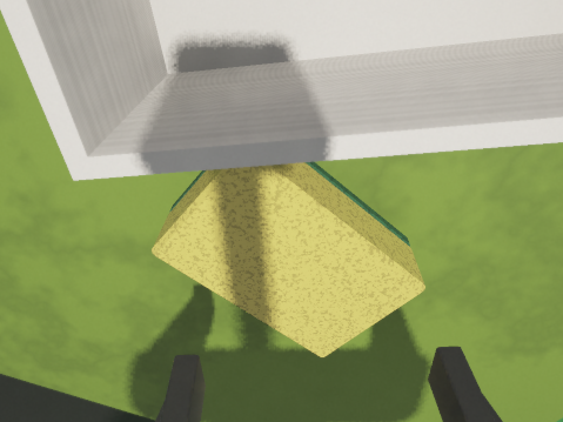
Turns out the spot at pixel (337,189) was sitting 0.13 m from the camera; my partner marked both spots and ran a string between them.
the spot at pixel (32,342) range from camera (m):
0.189
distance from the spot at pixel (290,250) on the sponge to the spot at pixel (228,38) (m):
0.061
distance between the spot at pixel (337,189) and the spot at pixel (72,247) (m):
0.103
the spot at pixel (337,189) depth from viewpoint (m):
0.13
